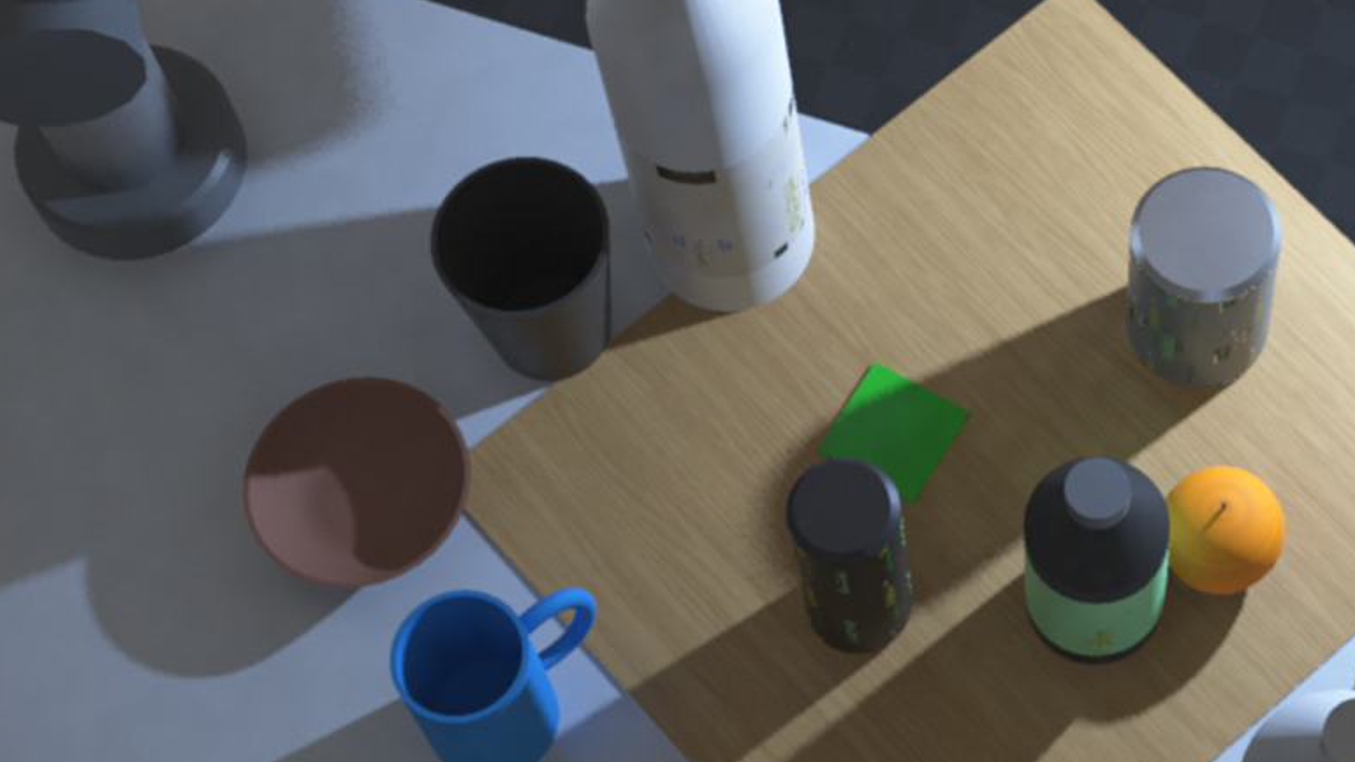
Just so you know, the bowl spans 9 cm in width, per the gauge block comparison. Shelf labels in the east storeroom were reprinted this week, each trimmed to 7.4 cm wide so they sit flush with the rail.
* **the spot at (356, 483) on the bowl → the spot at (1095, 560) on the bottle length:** 32 cm
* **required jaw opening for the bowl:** 9 cm
